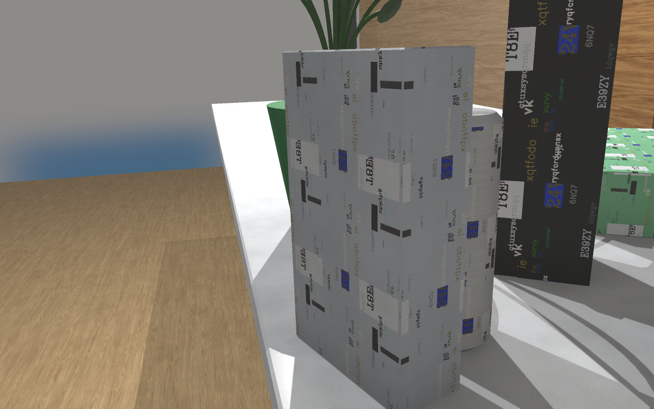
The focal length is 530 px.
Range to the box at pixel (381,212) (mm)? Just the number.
234
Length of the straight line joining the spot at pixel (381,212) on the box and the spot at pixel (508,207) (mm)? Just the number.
188
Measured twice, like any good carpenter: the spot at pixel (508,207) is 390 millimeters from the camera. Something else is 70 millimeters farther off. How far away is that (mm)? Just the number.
460
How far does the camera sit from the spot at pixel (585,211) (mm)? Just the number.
371
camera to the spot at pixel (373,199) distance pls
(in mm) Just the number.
238
